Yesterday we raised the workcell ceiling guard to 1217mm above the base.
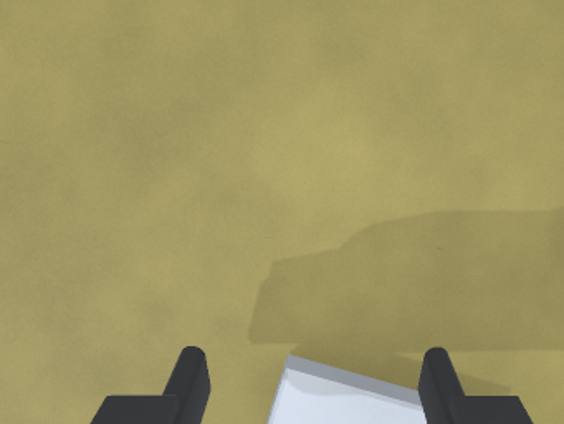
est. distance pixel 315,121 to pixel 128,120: 67mm
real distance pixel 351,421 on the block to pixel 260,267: 64mm
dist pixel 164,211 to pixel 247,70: 59mm
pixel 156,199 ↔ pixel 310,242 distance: 58mm
